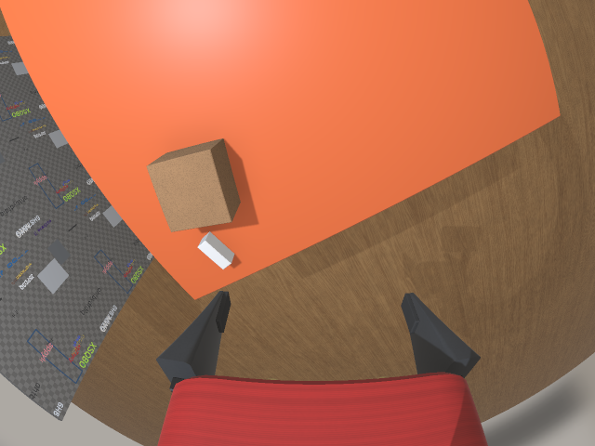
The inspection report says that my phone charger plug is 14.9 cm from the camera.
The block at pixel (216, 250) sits 35.7 cm from the camera.
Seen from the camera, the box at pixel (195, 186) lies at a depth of 28.2 cm.
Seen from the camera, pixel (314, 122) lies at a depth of 30.3 cm.
